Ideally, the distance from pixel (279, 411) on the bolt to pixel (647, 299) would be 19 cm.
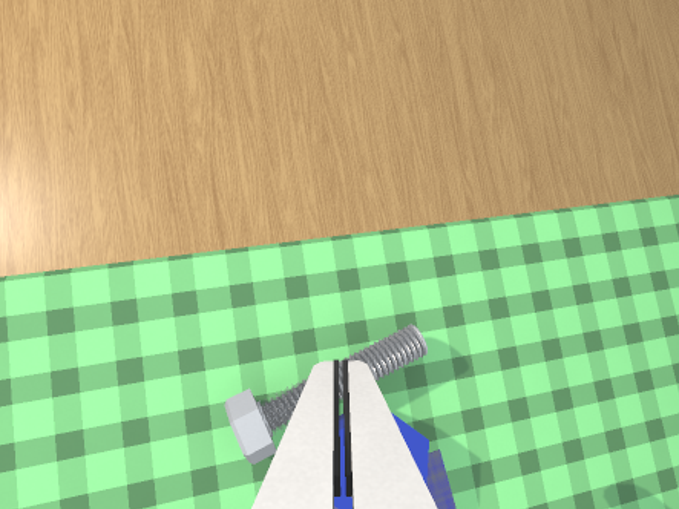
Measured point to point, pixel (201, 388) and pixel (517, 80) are 112 cm apart.
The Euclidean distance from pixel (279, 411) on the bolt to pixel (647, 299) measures 16 cm.
